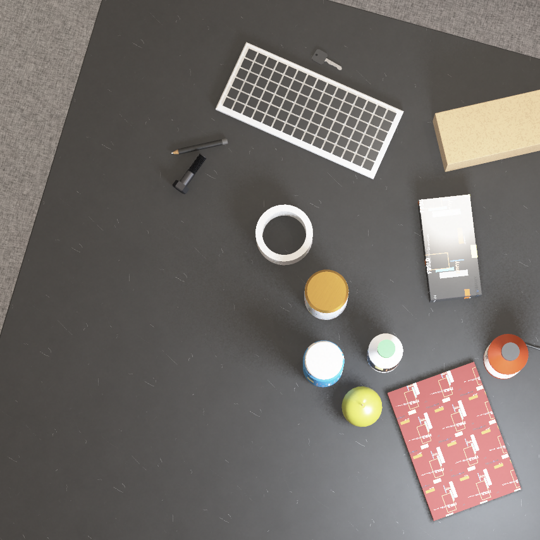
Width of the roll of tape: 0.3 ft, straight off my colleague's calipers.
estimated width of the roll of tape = 0.3 ft
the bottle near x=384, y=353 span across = 0.2 ft
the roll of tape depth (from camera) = 12.1 ft
